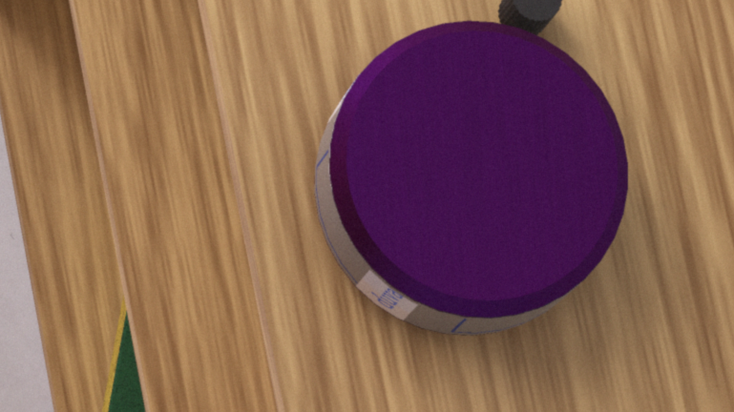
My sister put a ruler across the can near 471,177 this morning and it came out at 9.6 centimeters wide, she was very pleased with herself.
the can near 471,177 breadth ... 9.6 centimeters
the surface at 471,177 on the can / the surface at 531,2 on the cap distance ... 7 centimeters
